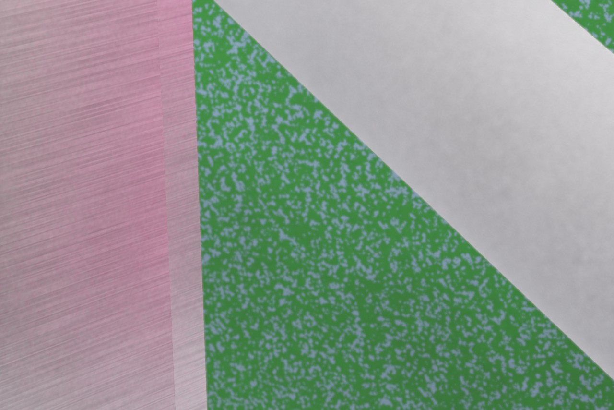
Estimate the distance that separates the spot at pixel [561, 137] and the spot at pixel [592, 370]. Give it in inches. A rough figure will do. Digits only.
15
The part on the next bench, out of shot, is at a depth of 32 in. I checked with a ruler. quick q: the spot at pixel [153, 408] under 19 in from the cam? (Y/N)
Y
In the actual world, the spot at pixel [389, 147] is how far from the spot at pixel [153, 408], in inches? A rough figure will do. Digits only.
5
